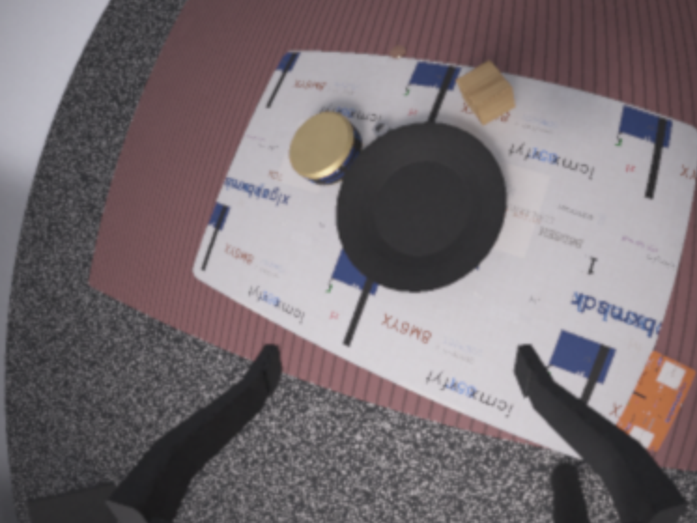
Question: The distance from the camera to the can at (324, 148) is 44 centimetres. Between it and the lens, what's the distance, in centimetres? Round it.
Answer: The can at (324, 148) sits 44 centimetres from the camera.

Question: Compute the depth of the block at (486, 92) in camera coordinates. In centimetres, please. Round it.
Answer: In camera coordinates, the block at (486, 92) has a depth of 36 centimetres.

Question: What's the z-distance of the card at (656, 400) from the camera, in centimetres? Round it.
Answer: The card at (656, 400) is at a depth of 28 centimetres.

